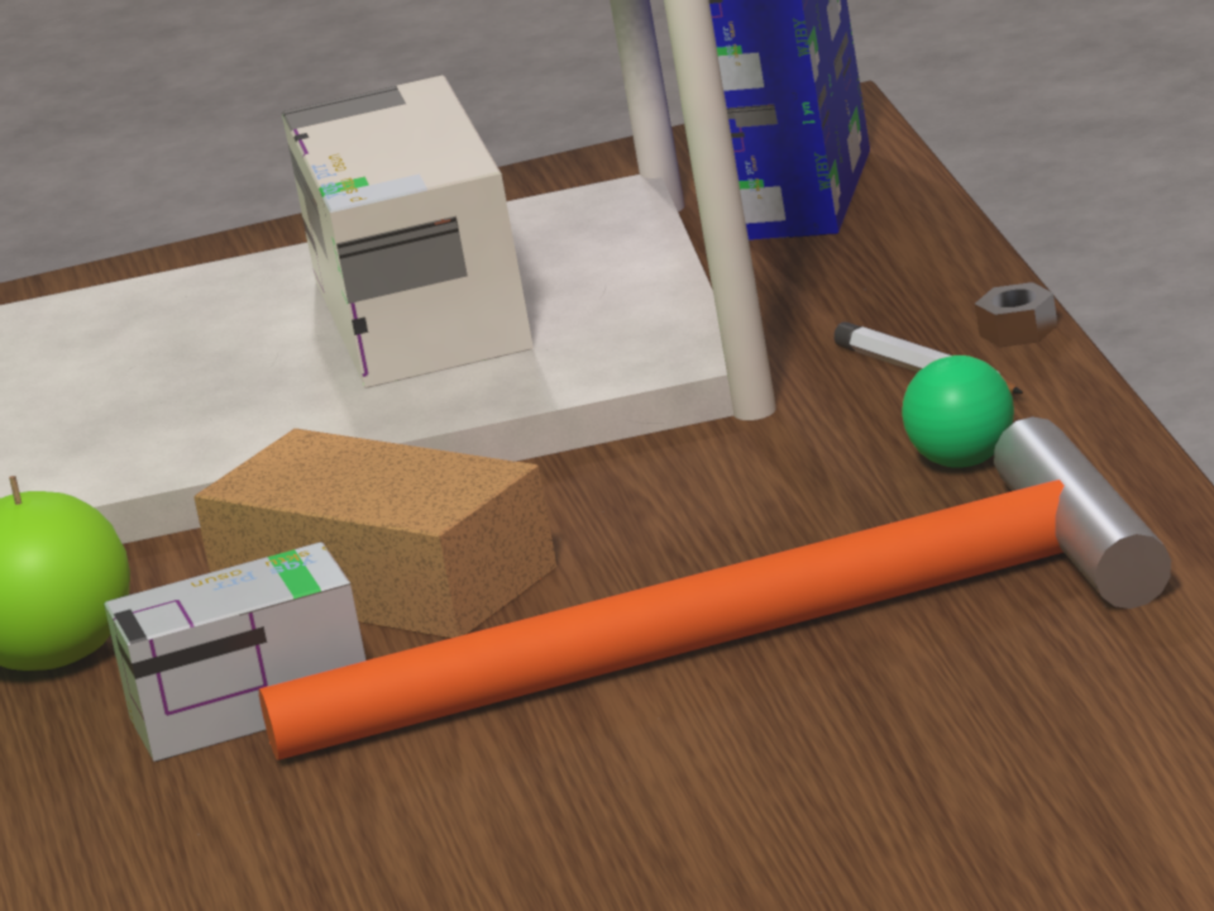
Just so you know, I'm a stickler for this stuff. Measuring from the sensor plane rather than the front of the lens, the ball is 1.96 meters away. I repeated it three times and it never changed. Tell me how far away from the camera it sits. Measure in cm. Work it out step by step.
Distance = 196.0 cm (as stated)
Answer: 196.0 cm
